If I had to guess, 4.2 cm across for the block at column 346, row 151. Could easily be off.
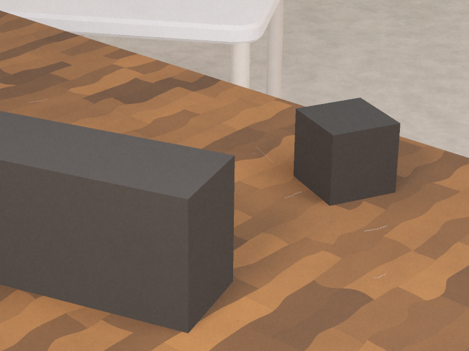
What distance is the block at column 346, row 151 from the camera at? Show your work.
Physical span ≈ 5.5 cm
Edges: (294, 150), (397, 153)
Span in the image = √((397 − 294)² + (153 − 150)²) = 103 px
Focal length ≈ 1180 px
Distance = focal length × physical span ÷ span in the image = 1180 × 5.5 ÷ 103 = 63.0 cm
